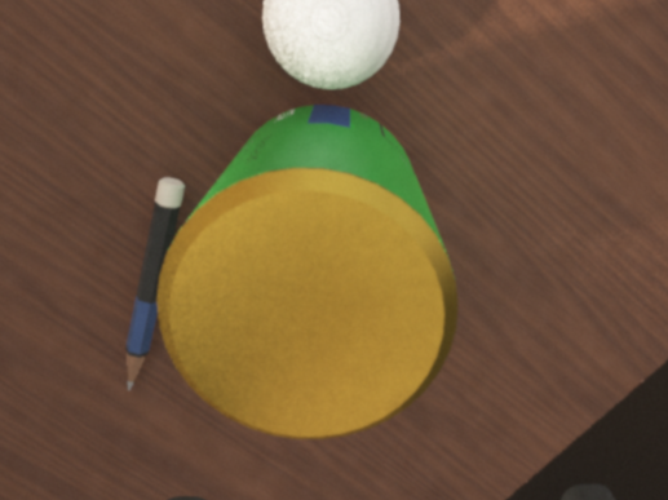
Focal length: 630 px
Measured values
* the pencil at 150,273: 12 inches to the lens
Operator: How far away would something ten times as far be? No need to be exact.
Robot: 120 inches
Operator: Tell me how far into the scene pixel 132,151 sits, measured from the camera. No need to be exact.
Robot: 12 inches
